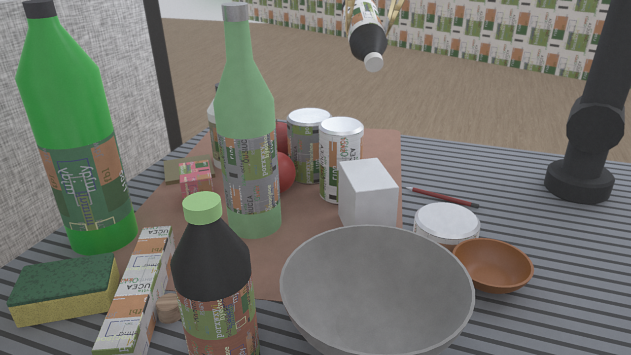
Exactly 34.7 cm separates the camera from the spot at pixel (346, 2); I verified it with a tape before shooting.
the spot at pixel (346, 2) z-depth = 34.7 cm.
